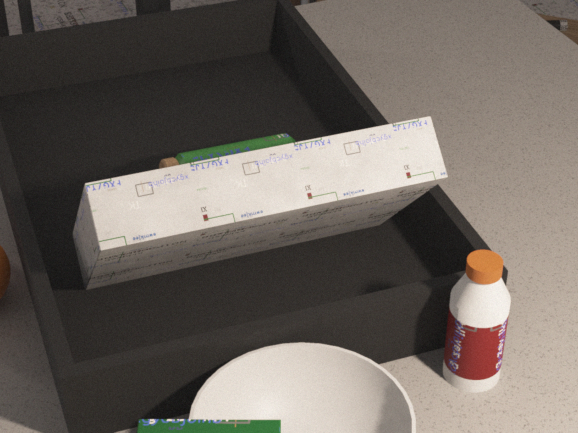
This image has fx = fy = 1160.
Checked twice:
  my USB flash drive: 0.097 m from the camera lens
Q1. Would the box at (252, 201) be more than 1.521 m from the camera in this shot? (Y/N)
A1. N

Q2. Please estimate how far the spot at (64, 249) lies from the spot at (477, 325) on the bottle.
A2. The distance is about 0.44 m.

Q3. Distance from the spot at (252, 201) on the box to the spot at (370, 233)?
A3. It's about 0.253 m.

